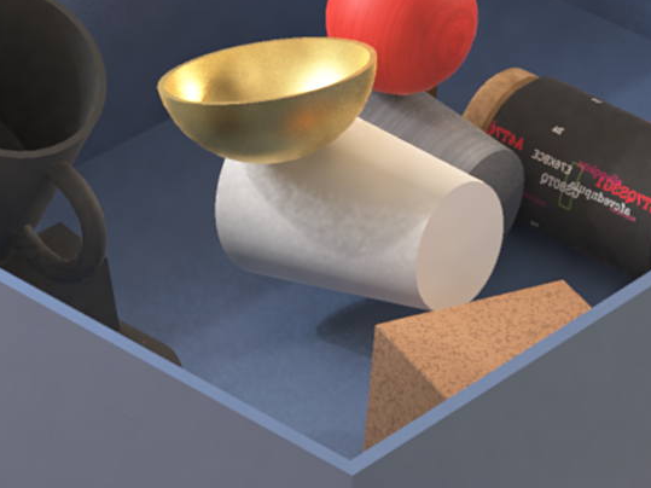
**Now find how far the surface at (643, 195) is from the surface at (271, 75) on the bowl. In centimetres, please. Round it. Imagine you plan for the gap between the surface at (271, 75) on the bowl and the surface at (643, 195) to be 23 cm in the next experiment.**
~18 cm

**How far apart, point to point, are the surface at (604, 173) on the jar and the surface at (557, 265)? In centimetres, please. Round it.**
~6 cm

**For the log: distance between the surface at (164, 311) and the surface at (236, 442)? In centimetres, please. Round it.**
~35 cm

